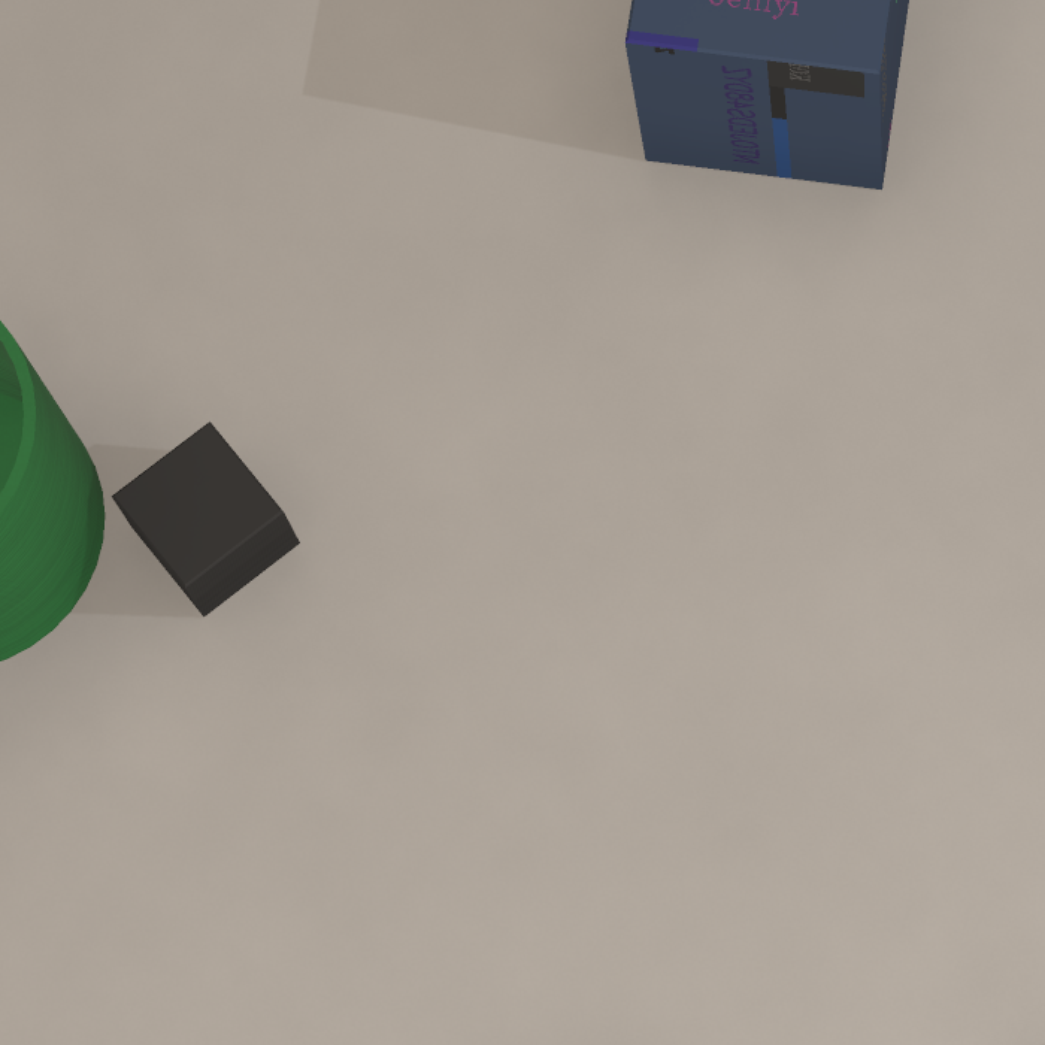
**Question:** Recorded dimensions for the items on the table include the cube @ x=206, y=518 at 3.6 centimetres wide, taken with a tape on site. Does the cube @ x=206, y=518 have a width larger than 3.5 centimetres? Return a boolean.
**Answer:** true

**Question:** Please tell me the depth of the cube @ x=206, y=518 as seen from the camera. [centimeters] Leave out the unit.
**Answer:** 123.5

